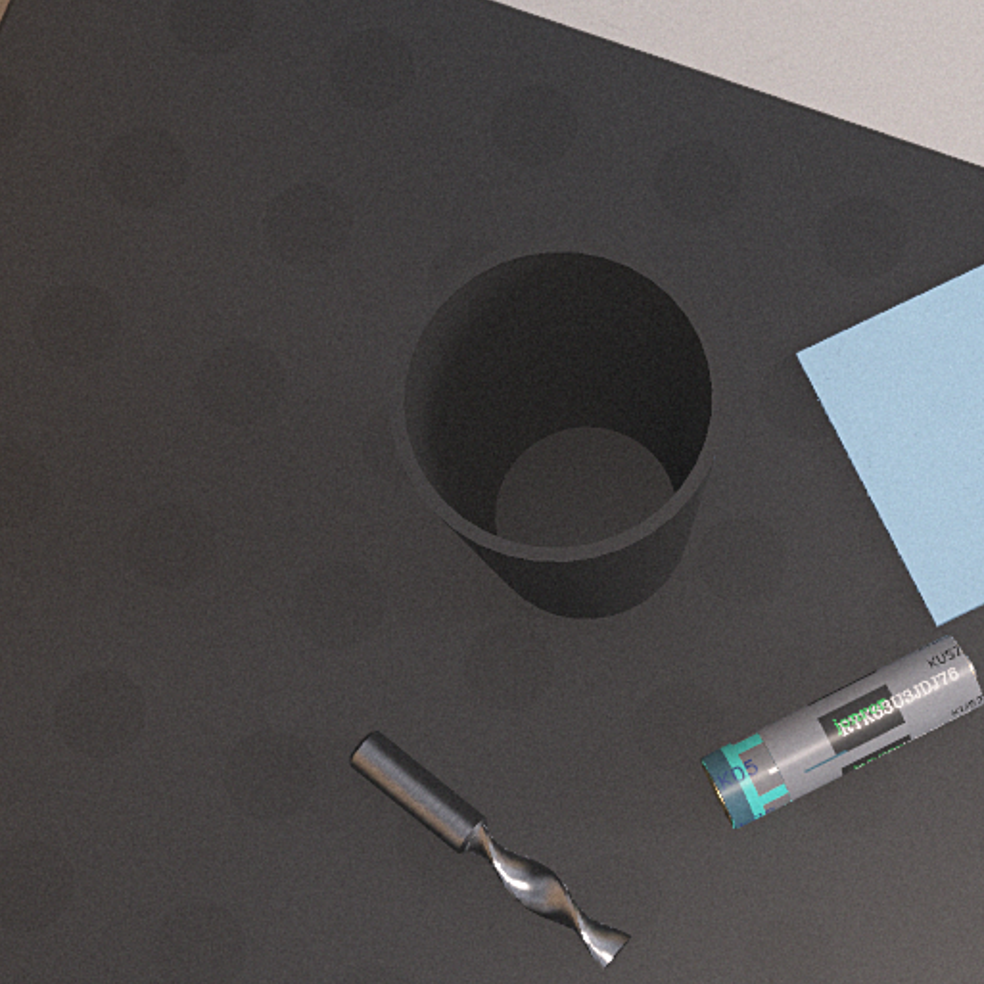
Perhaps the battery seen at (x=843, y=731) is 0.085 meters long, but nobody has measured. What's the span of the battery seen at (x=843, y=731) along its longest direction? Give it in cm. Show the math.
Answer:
Distance from the camera: about 75.5 cm
Opposite edges: (715, 795), (970, 666)
Apparent span = sqrt((970 - 715)^2 + (795 - 666)^2) = 286 px
Focal length: about 3300 px
Real span = distance from the camera * apparent span / focal length = 75.5 * 286 / 3300 = 6.5 cm
